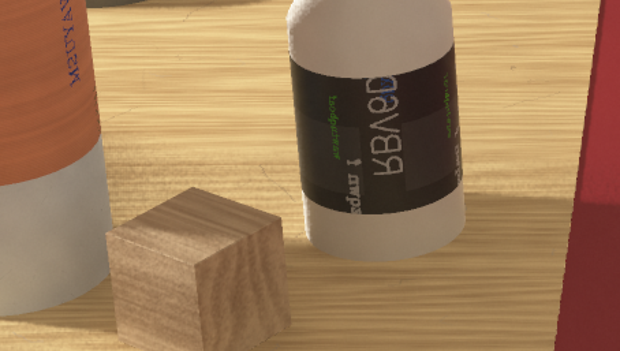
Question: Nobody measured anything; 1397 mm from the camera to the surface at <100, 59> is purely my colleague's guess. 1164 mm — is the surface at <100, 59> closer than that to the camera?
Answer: Yes

